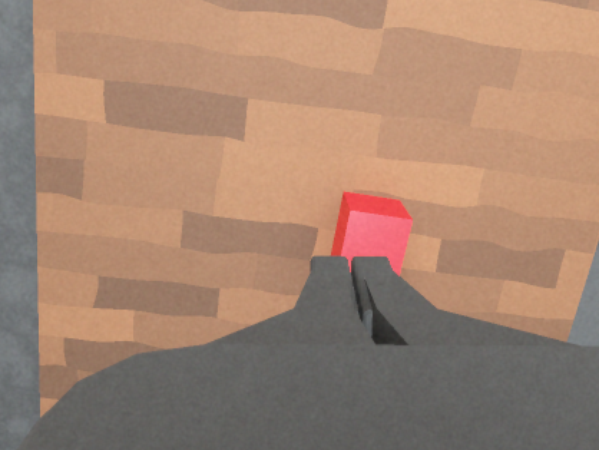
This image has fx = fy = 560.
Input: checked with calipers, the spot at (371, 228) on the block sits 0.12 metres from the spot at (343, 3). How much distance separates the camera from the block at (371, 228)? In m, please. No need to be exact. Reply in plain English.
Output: The camera is 0.3 metres from the block at (371, 228).
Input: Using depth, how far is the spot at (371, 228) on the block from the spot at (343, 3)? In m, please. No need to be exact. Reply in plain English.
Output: I get 0.12 metres.
